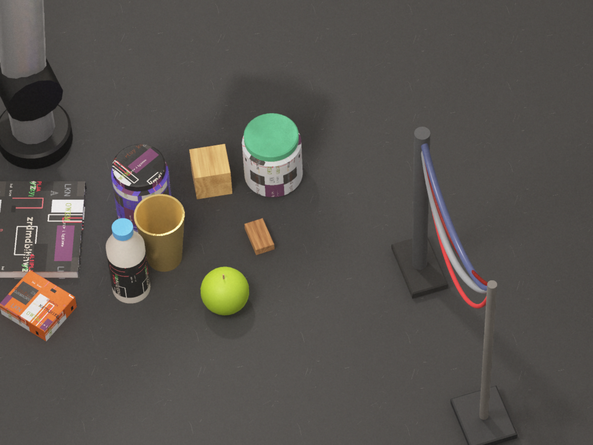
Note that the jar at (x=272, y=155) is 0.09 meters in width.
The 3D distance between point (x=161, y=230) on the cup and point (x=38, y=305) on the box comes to 0.22 meters.
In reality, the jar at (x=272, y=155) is 0.09 meters wide.
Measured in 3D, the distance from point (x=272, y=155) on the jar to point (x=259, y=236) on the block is 0.13 meters.
